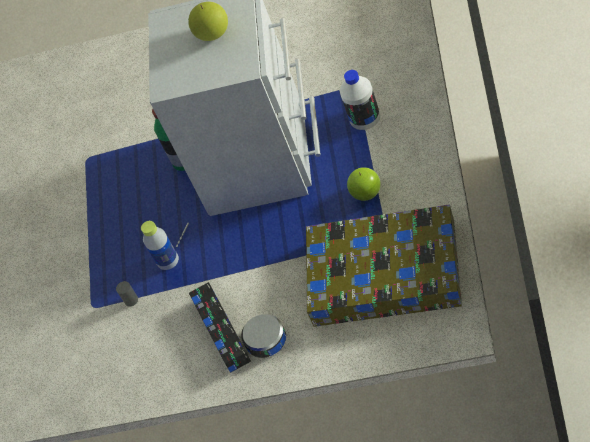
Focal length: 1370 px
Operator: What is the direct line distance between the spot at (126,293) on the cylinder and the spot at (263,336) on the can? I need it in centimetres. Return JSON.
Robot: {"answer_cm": 32}
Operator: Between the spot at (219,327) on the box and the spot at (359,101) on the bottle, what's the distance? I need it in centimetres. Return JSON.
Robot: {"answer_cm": 57}
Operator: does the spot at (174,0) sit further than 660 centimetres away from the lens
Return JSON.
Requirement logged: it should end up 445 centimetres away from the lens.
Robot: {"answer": false}
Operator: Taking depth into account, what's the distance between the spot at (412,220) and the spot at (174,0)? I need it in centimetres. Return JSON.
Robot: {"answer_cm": 206}
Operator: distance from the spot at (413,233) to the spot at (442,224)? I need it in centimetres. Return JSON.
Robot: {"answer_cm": 6}
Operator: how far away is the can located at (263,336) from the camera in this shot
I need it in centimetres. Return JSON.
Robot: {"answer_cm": 269}
